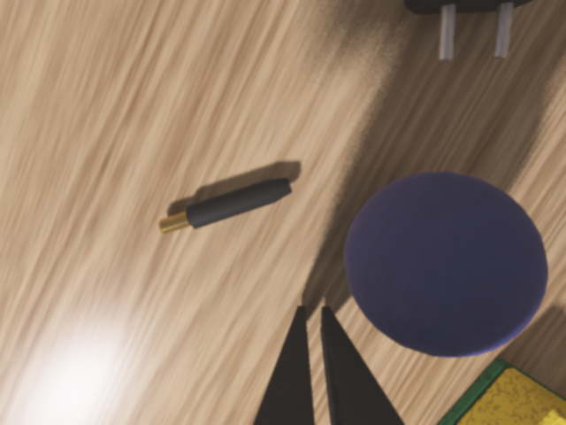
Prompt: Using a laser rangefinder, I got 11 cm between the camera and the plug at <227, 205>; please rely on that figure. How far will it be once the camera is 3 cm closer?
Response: 8 cm

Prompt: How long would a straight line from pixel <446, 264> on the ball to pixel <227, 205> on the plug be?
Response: 7 cm

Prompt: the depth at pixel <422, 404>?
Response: 16 cm

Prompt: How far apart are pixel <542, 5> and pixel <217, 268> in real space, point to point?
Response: 15 cm

